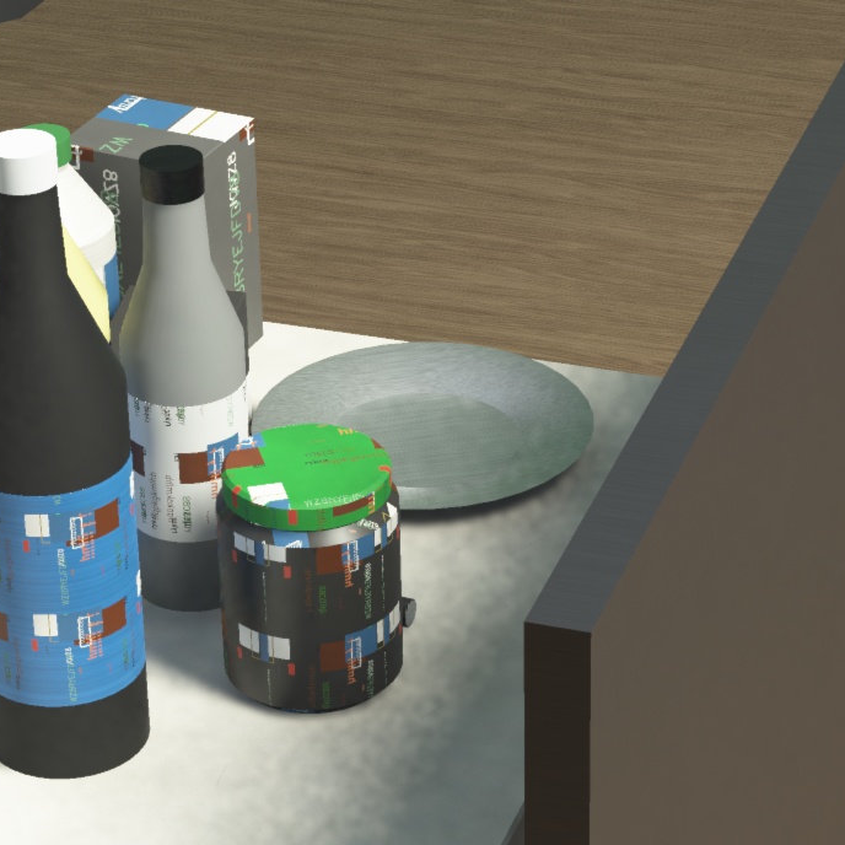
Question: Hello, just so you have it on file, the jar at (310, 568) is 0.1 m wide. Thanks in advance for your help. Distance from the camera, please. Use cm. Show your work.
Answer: Physical span = 10.0 cm, as given
Edges: (219, 573), (399, 563)
Span in the image = sqrt((399 - 219)^2 + (573 - 563)^2) = 180 px
Focal length: about 3510 px
Distance = focal length * physical span / span in the image = 3510 * 10.0 / 180 = 195.0 cm
